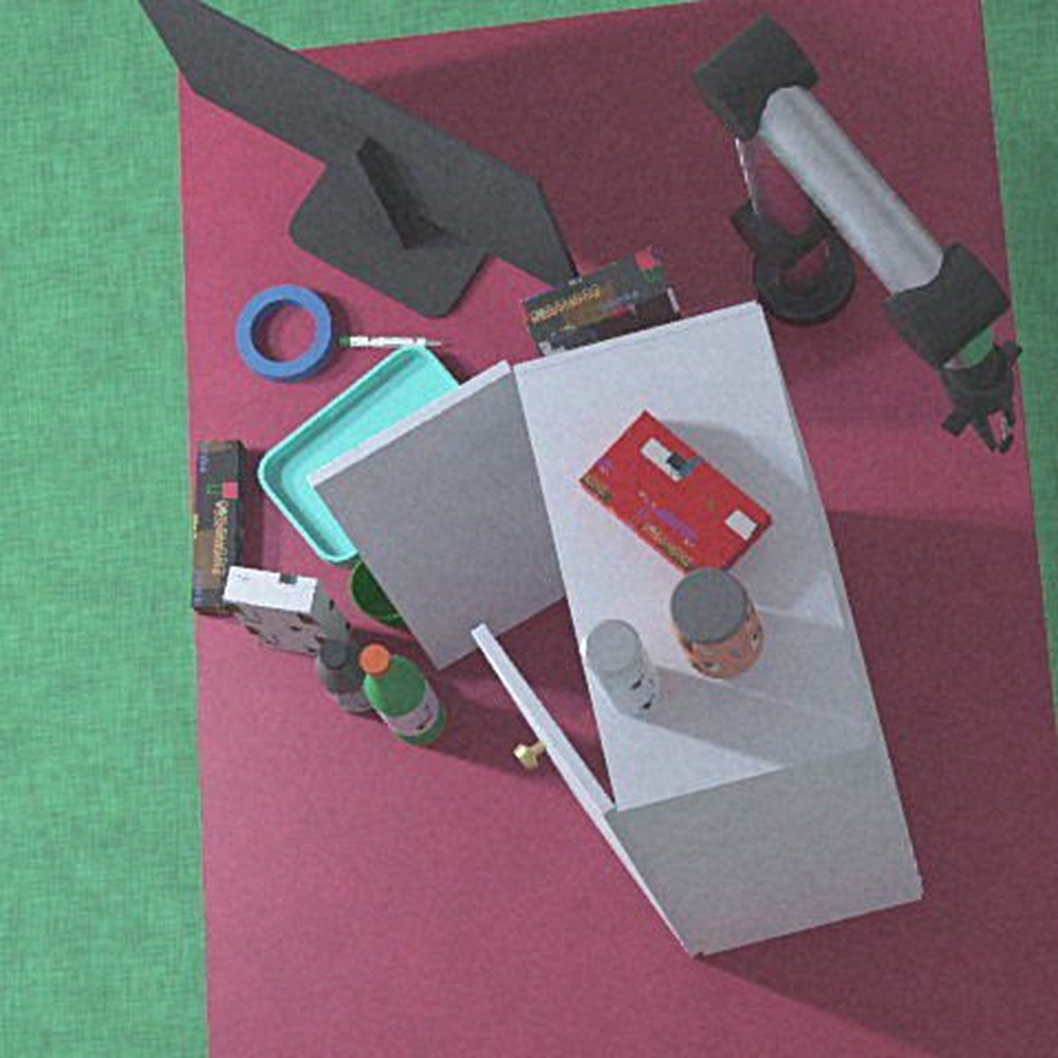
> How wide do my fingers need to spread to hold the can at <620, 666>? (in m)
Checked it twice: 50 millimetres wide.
0.05
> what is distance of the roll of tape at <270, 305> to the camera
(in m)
4.37
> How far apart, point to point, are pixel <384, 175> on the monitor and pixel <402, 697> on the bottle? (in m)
0.57
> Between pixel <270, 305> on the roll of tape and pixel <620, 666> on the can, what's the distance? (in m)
1.1
